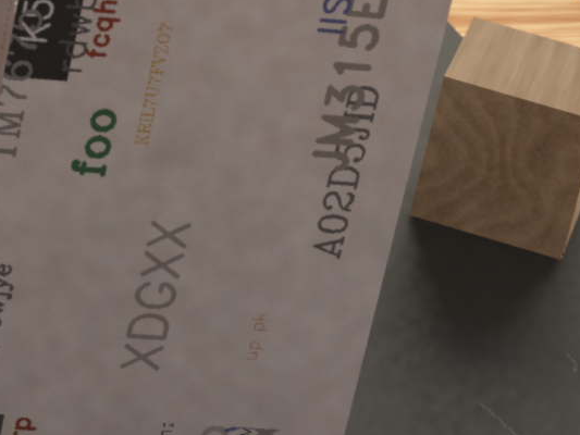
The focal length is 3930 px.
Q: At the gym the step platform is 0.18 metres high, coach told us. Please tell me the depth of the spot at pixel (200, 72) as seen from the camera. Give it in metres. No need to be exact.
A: 0.78 metres, roughly.
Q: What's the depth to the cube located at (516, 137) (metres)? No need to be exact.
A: The camera is 0.94 metres from the cube located at (516, 137).
